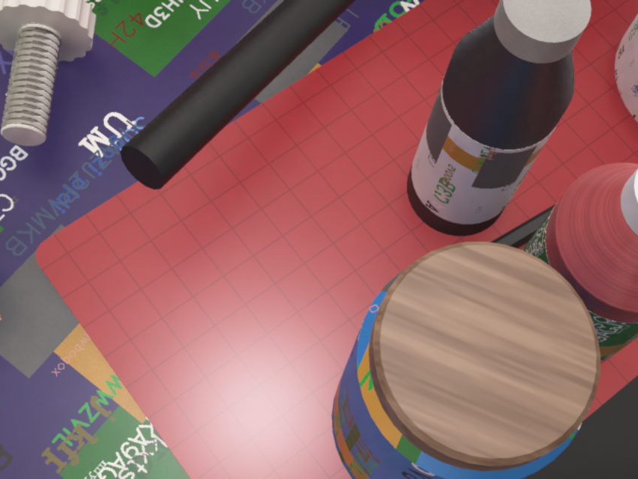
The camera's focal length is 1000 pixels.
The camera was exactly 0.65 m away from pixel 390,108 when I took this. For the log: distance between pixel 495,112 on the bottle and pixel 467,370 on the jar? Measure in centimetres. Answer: 13.5 centimeters
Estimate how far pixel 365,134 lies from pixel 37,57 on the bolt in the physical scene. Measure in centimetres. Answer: 20.6 centimeters
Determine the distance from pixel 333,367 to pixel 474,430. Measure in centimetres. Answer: 18.4 centimeters
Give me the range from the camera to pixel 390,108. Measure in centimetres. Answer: 65 centimeters
